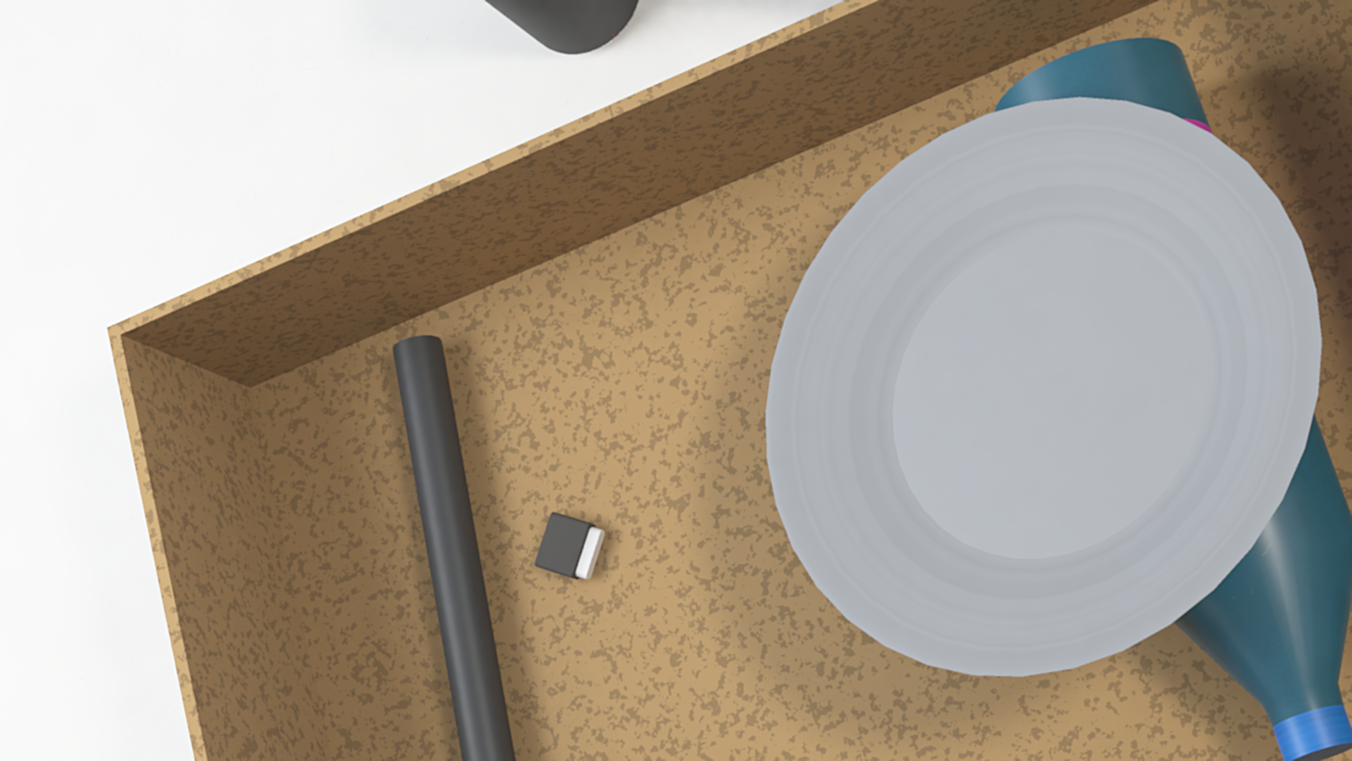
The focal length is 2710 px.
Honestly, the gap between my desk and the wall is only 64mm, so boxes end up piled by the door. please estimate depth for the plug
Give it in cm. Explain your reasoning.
True span ≈ 2.8 cm
Opposite edges: (543, 538), (597, 555)
Span in the image = sqrt((597 - 543)^2 + (555 - 538)^2) = 57 px
Depth = focal length * true span / span in the image = 2710 * 2.8 / 57 = 133.1 cm
